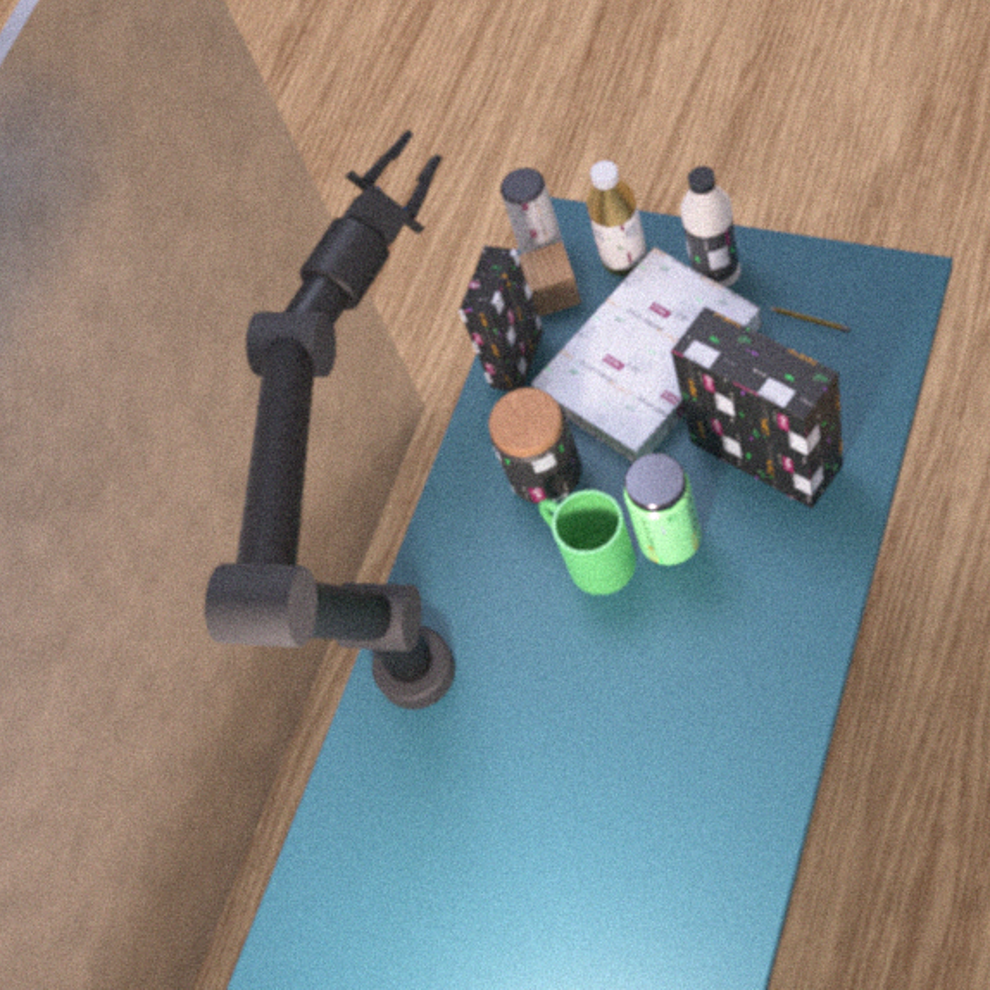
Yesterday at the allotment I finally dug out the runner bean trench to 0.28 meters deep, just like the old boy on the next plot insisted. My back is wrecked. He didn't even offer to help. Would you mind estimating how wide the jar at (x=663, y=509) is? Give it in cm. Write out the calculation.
Depth ≈ 163.2 cm
Endpoints: (631, 518), (692, 499)
Apparent size = √((692 - 631)² + (518 - 499)²) = 64 px
Focal length ≈ 1600 px
Actual size = depth · apparent size / focal length = 163.2 · 64 / 1600 = 6.5 cm
